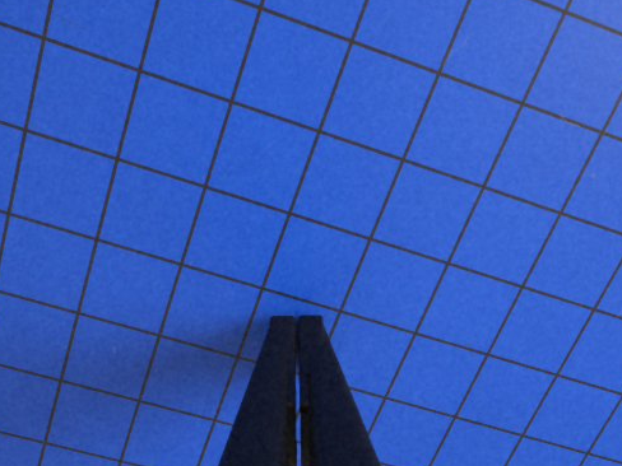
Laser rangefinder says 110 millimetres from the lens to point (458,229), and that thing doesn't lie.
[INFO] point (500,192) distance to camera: 108 millimetres.
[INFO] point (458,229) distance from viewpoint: 110 millimetres.
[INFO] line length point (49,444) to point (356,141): 93 millimetres.
